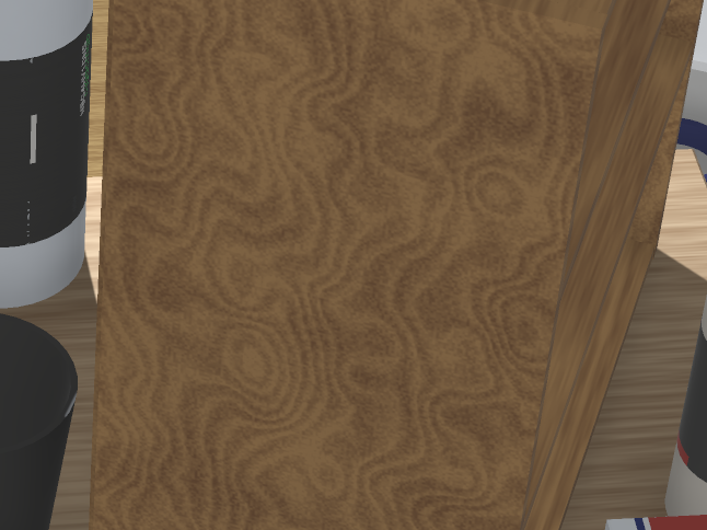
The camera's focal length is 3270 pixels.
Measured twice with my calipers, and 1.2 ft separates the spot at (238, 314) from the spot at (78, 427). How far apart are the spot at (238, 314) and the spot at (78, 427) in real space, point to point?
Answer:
1.2 ft
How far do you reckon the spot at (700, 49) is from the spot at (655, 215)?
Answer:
4.5 ft
